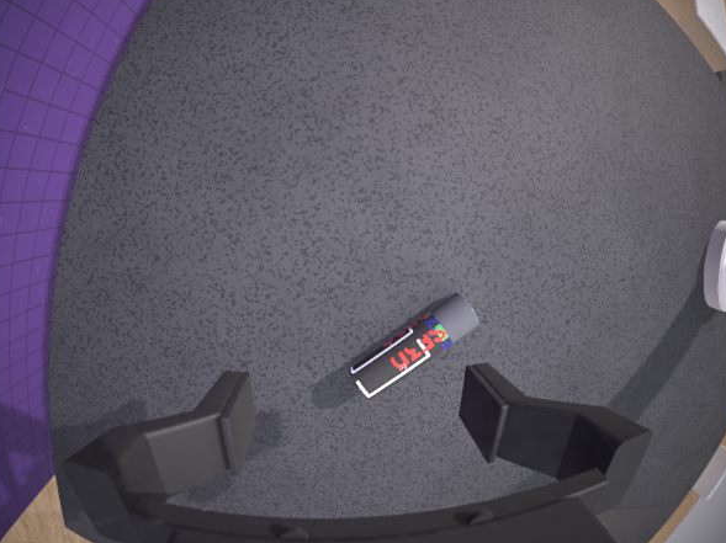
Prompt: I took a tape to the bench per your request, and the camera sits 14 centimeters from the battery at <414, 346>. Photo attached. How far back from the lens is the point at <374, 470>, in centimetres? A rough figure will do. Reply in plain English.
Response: Along the camera's viewing axis, the point at <374, 470> is 17 centimeters out.

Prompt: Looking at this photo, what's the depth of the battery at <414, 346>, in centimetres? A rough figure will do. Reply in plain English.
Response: The depth at the battery at <414, 346> is 14 centimeters.

